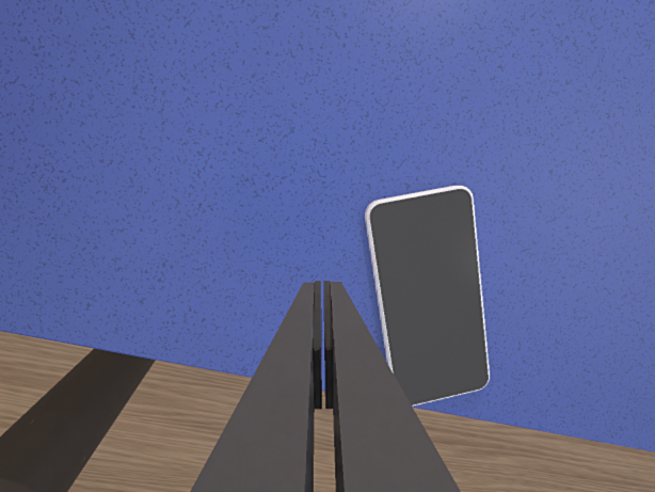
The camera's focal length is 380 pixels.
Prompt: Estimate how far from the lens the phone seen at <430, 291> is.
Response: The camera is 27.8 cm from the phone seen at <430, 291>.

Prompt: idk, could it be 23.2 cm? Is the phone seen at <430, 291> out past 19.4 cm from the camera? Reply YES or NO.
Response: YES

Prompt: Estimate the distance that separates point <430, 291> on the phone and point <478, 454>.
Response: That's roughly 121.4 cm.

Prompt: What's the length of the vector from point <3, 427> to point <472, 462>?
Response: Straight line: 135.9 cm.

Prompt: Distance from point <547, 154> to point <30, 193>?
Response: Roughly 35 cm in a straight line.

